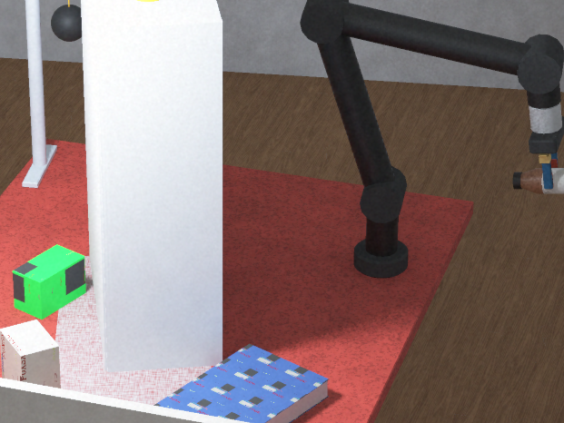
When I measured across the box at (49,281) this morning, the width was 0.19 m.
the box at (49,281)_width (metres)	0.19
